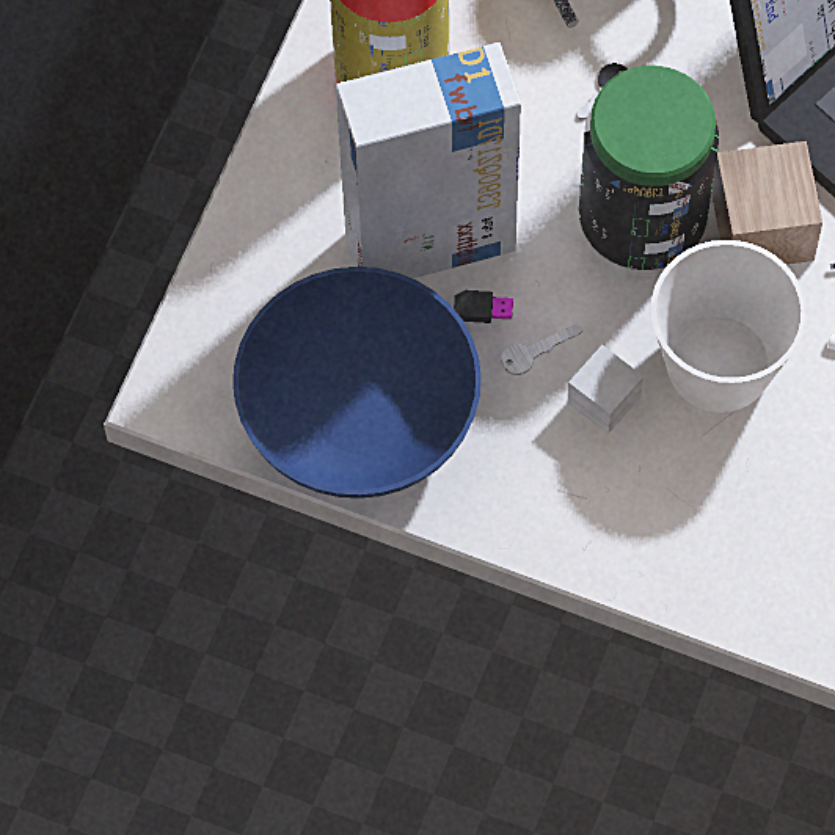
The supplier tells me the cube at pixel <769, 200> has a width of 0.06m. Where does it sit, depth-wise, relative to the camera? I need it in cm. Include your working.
True size ≈ 6.0 cm (given)
Endpoints: (717, 213), (816, 200)
Size in the image = √((816 − 717)² + (213 − 200)²) = 100 px
Focal length ≈ 3650 px
Distance = focal length × true size / size in the image = 3650 × 6.0 / 100 = 219.0 cm
